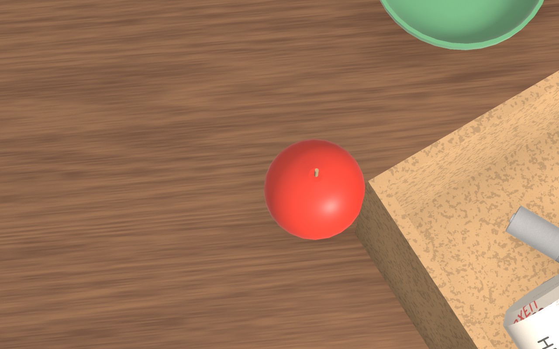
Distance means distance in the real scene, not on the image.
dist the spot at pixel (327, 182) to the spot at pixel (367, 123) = 9.6 centimetres
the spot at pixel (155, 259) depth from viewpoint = 83.3 centimetres
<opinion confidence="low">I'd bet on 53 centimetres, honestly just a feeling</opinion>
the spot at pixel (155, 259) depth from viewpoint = 83.3 centimetres
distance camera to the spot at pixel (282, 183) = 79.1 centimetres
